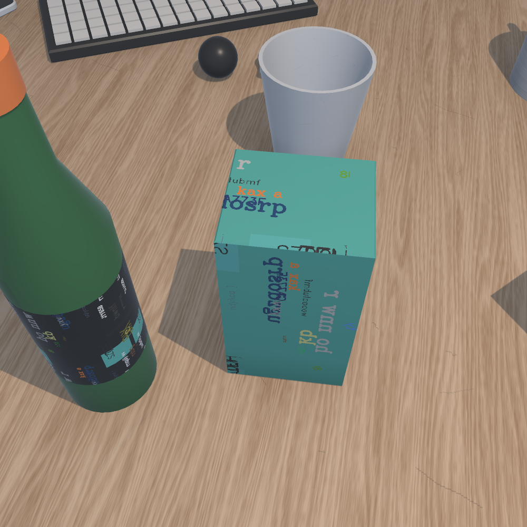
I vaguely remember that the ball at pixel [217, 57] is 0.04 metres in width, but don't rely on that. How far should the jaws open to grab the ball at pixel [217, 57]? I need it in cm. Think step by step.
Distance from the camera ~ 54.5 cm
Edges: (198, 57), (237, 57)
Size in the image = 237 - 198 = 39 px
Focal length ~ 550 px
Physical size = distance from the camera * size in the image / focal length = 54.5 * 39 / 550 = 3.9 cm
